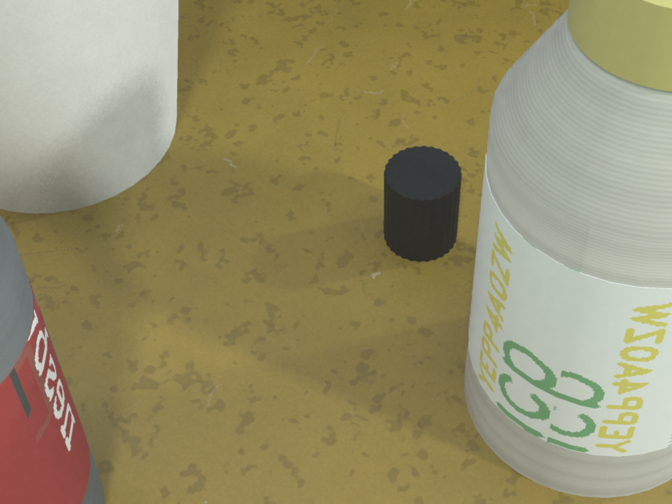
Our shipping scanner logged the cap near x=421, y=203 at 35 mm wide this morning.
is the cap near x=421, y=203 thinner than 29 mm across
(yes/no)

No

